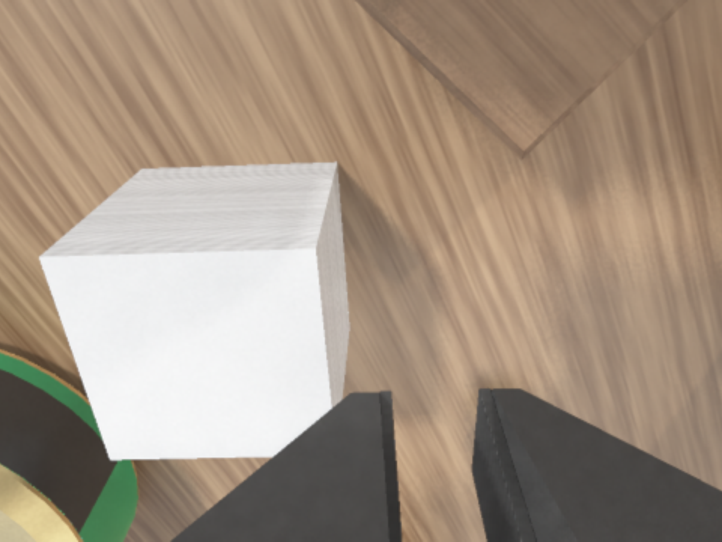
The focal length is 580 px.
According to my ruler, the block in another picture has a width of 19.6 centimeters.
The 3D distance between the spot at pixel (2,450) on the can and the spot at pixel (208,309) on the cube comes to 6.7 centimeters.
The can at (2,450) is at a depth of 12.1 centimeters.
